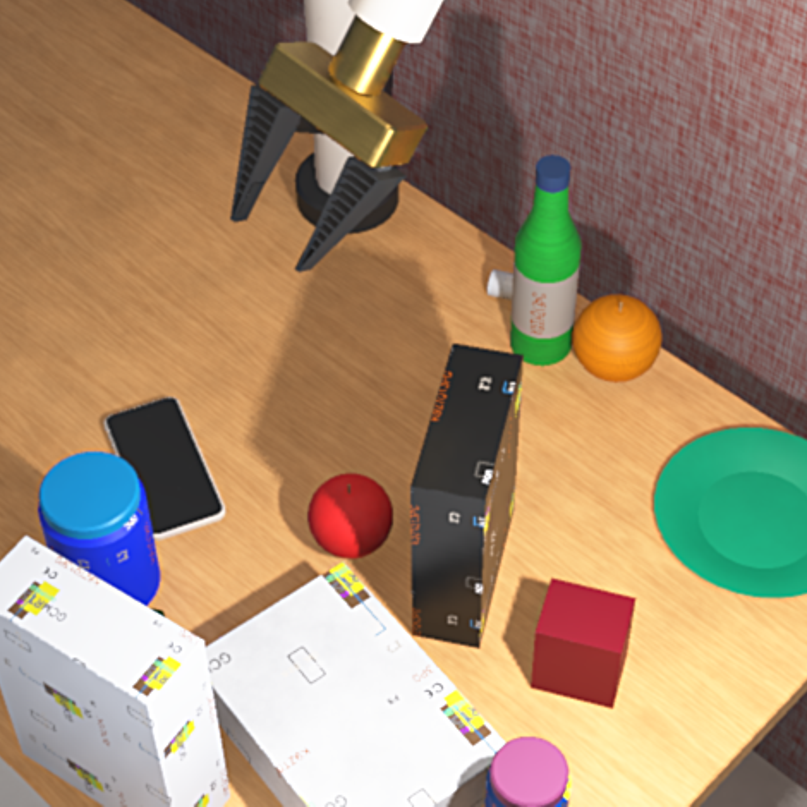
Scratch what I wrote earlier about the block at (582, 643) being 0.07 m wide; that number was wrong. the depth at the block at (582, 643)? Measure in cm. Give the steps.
Physical size ≈ 7.1 cm
Endpoints: (537, 632), (625, 653)
Size in pixels = √((625 − 537)² + (653 − 632)²) = 90 px
Focal length ≈ 1860 px
Depth = focal length × physical size / size in pixels = 1860 × 7.1 / 90 = 146.7 cm
